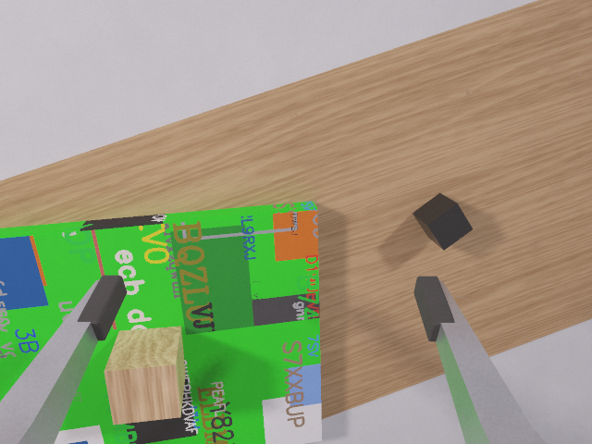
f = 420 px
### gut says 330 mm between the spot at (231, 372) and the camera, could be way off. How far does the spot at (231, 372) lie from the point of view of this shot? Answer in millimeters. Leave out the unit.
236

